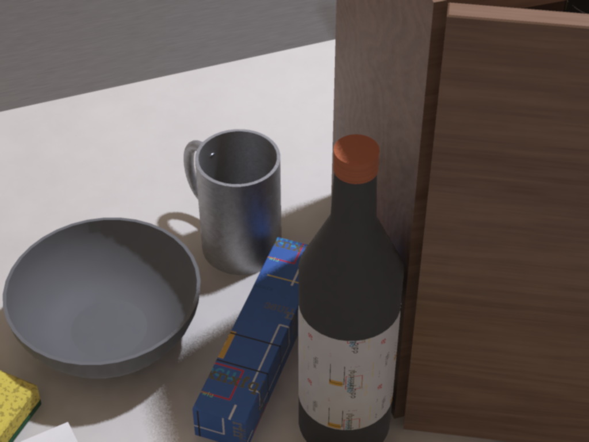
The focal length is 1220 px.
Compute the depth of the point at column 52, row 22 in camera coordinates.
2943 mm, roughly.
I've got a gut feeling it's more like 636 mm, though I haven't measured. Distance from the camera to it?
Around 2943 mm.
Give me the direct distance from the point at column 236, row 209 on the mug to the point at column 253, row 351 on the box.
About 130 mm, straight-line.
